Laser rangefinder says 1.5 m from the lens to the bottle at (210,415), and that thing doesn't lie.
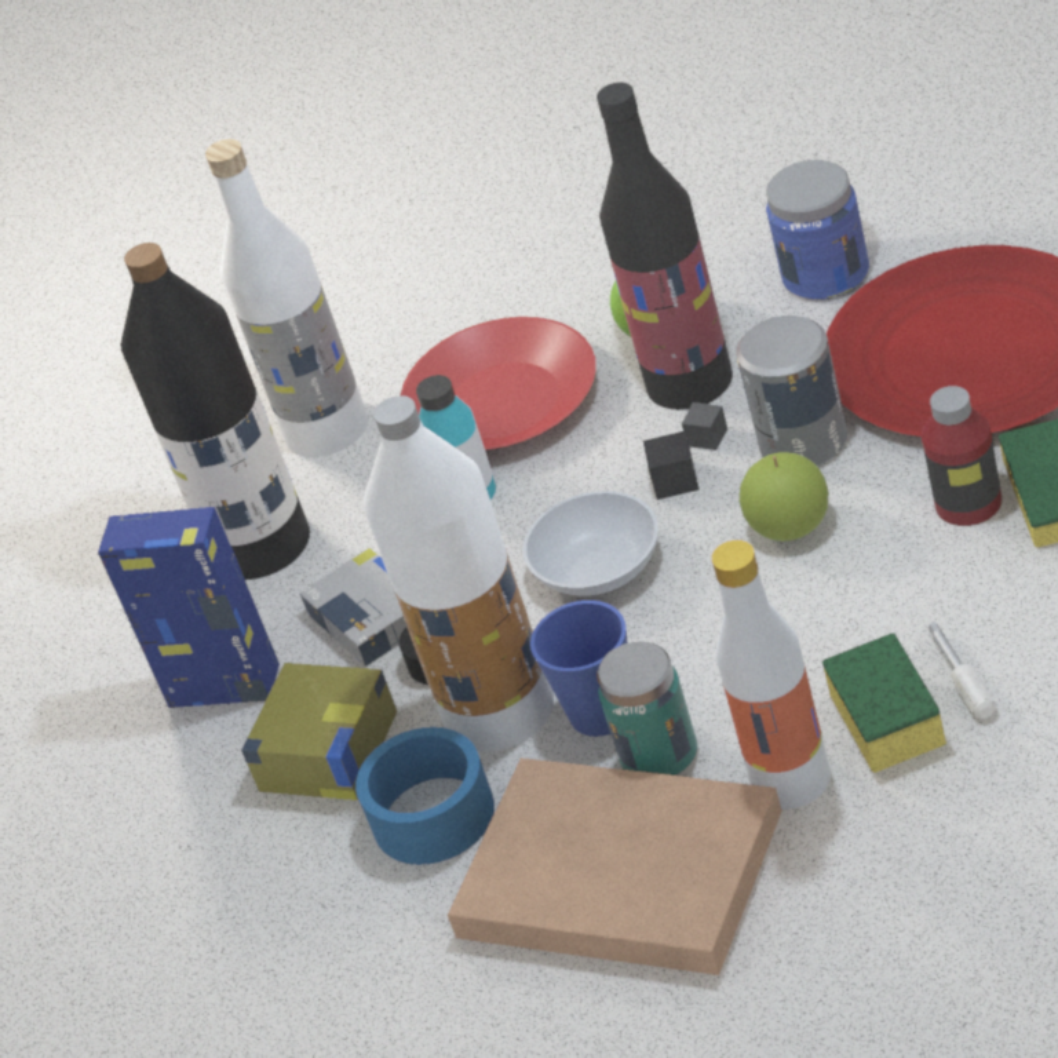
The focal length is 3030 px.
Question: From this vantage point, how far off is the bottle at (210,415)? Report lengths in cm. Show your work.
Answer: Depth = 150.0 cm (as stated)
Answer: 150.0 cm
